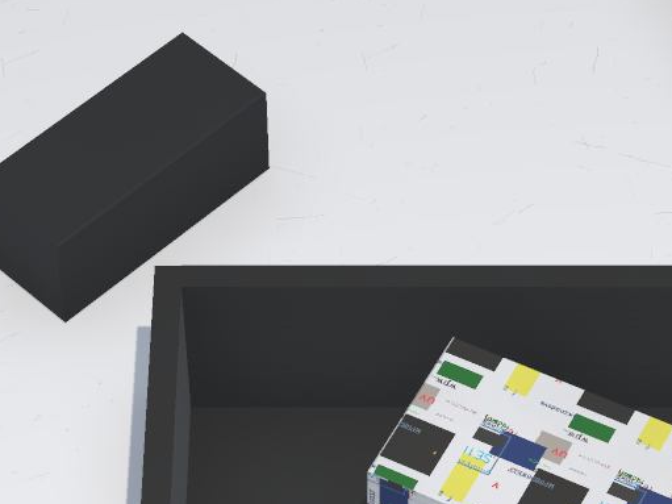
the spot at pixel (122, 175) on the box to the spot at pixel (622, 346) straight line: 20.5 cm
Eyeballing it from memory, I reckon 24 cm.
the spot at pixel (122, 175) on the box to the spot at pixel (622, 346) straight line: 20.5 cm
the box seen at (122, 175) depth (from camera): 119 cm
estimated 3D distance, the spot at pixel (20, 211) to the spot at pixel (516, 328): 19.7 cm
